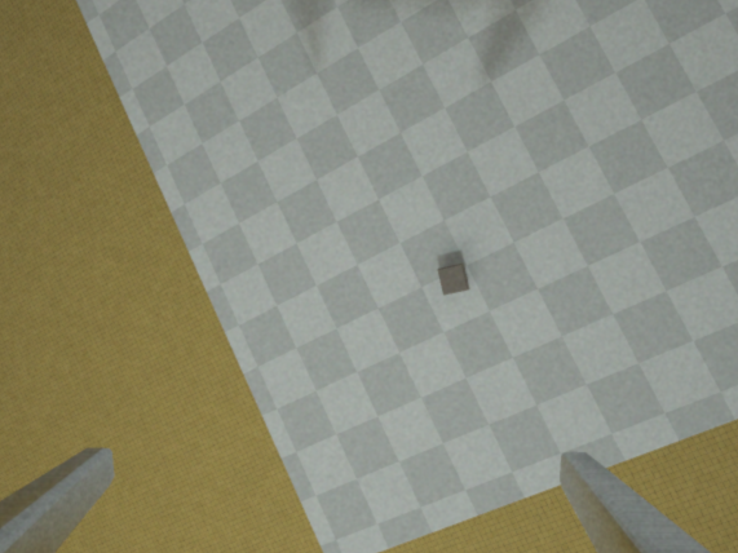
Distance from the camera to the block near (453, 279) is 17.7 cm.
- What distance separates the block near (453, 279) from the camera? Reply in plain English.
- The block near (453, 279) sits 17.7 cm from the camera.
